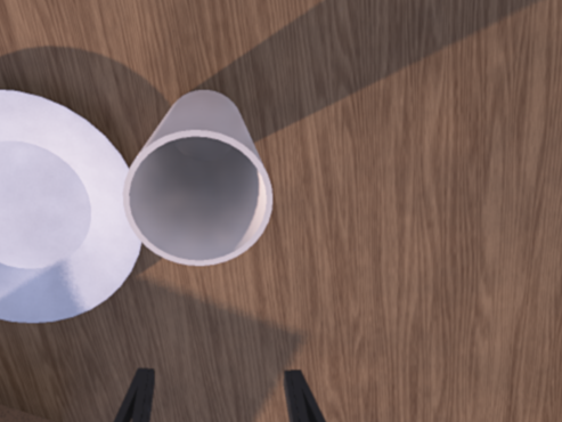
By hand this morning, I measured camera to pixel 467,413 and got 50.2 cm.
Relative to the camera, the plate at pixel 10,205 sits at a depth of 37.9 cm.
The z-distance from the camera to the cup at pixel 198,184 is 35.1 cm.
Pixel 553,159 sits 40.5 cm from the camera.
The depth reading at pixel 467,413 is 50.2 cm.
